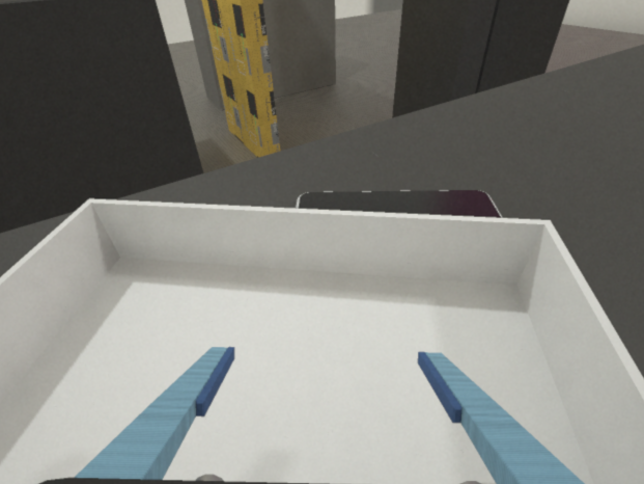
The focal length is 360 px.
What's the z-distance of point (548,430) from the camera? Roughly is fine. About 14 centimetres
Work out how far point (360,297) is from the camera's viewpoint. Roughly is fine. About 20 centimetres
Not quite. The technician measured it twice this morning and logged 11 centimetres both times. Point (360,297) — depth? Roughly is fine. 11 centimetres
